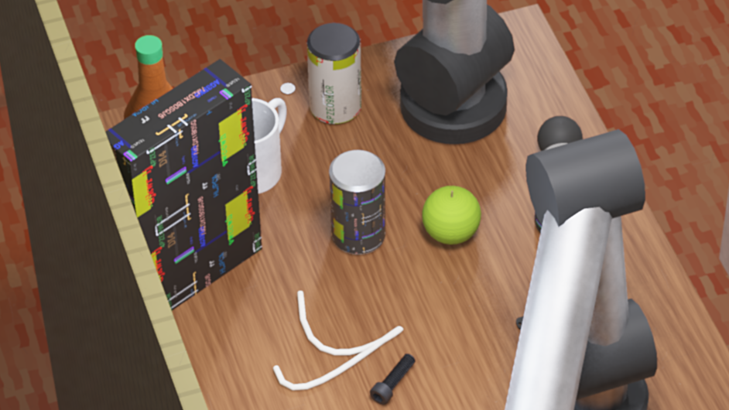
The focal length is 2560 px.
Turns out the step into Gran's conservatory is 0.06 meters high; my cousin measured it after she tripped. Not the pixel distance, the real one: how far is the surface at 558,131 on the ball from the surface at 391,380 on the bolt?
Roughly 0.41 meters in a straight line.
